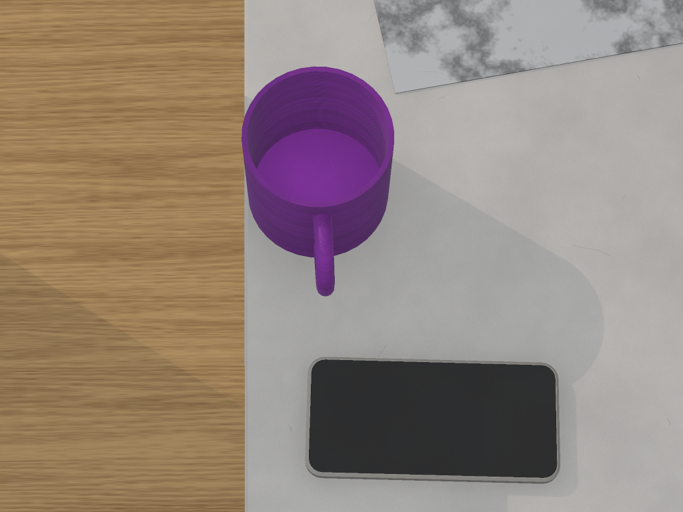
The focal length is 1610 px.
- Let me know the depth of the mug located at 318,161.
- 37.7 inches.
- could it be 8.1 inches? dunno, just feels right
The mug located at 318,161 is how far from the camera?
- 37.7 inches.
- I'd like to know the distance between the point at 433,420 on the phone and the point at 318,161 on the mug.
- 6.7 inches.
